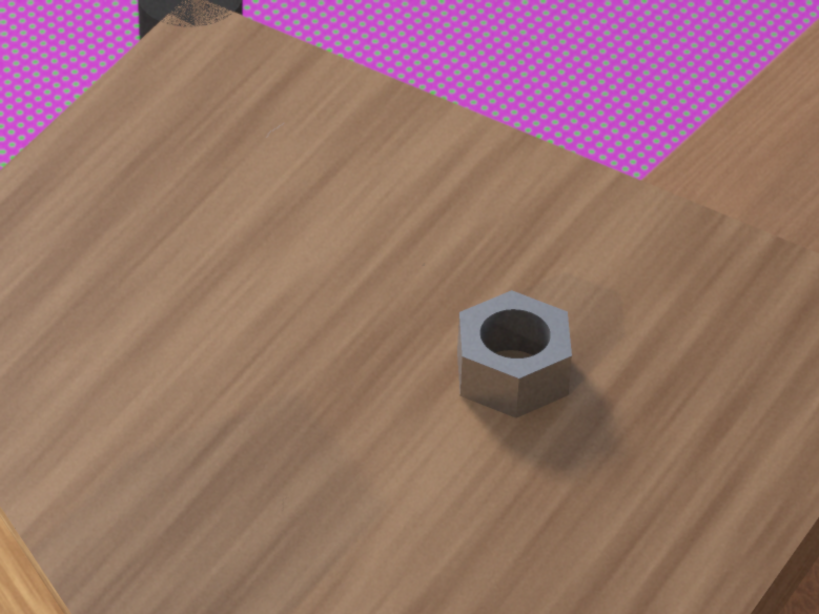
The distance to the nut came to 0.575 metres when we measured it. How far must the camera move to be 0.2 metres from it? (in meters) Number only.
0.375

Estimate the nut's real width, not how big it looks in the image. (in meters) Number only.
0.02

